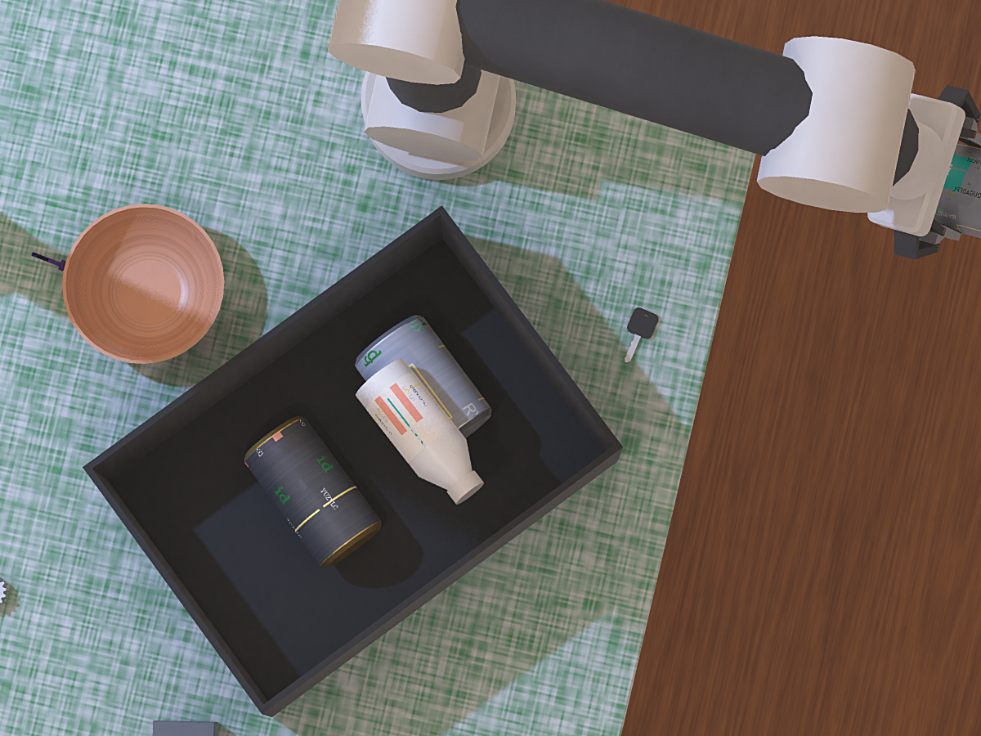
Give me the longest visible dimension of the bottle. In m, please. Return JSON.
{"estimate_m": 0.13}

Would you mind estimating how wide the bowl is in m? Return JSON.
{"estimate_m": 0.14}

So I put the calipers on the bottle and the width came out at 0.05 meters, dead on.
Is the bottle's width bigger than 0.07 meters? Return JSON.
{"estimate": false}

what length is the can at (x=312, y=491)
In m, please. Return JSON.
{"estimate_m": 0.12}

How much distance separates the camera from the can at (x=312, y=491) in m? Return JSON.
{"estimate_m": 2.63}

